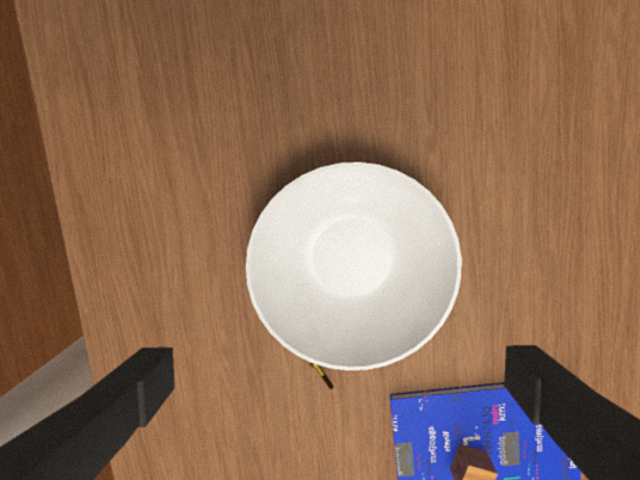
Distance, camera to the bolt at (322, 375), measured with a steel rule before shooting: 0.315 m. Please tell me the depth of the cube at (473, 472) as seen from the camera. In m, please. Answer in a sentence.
The depth of the cube at (473, 472) is 0.3 m.
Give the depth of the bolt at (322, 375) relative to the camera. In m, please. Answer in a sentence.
The camera sees the bolt at (322, 375) at a depth of 0.315 m.
